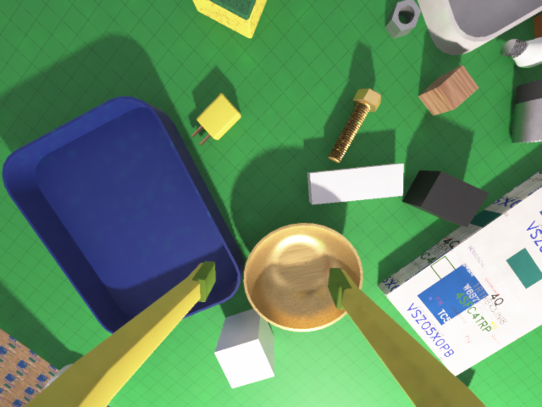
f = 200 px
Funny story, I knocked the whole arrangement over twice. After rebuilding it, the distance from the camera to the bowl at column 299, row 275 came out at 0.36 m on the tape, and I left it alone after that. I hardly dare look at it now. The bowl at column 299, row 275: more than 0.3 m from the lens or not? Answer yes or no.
Yes
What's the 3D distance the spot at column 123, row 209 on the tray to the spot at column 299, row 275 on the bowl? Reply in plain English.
A straight line from the spot at column 123, row 209 on the tray to the spot at column 299, row 275 on the bowl would be 0.32 m long.
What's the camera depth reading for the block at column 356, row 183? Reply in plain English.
Relative to the camera, the block at column 356, row 183 sits at a depth of 0.31 m.
